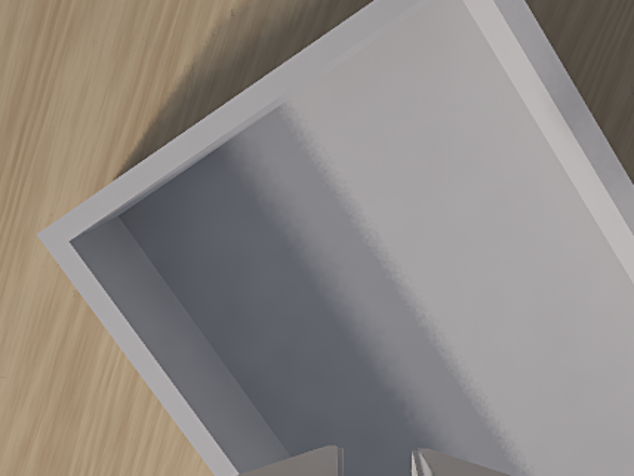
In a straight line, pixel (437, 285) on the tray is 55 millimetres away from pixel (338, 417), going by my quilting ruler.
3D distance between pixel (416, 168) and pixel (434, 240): 23 millimetres
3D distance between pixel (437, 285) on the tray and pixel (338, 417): 55 millimetres
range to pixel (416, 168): 230 millimetres
